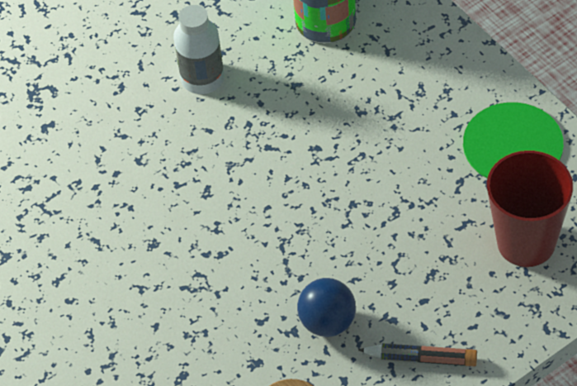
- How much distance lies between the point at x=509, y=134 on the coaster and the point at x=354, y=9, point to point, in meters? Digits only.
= 0.22
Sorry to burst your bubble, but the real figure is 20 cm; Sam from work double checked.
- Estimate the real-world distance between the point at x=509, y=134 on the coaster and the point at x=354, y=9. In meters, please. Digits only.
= 0.2
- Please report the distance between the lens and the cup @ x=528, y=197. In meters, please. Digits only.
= 1.76
